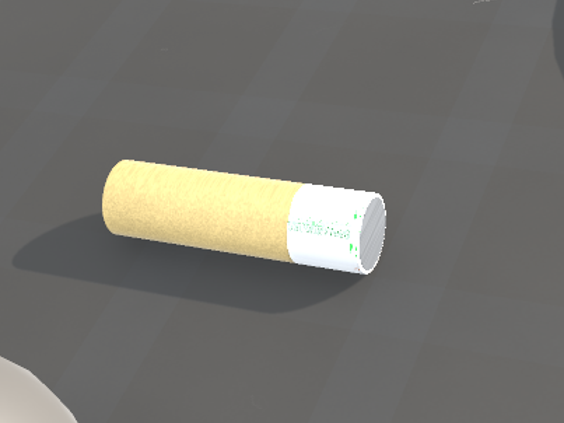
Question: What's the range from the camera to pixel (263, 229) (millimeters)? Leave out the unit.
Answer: 291

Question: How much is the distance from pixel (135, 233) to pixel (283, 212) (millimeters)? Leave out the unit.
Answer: 40

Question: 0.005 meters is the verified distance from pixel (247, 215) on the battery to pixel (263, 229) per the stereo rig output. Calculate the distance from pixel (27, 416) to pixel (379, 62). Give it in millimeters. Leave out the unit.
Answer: 173

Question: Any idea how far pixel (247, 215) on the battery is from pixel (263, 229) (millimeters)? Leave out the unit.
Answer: 5

